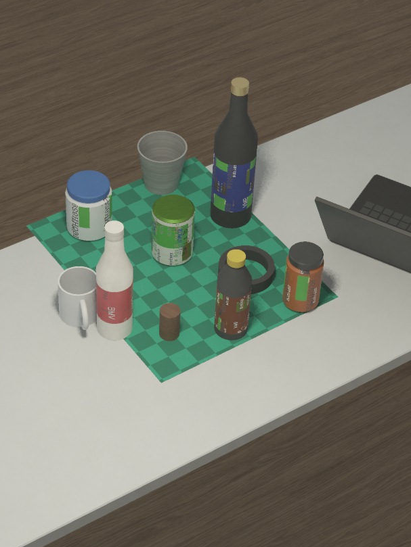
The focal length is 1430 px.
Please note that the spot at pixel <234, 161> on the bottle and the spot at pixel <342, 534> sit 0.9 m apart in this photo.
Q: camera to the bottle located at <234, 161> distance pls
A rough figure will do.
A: 2.1 m from the camera.
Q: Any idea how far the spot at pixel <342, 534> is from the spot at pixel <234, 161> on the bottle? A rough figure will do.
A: 0.9 m
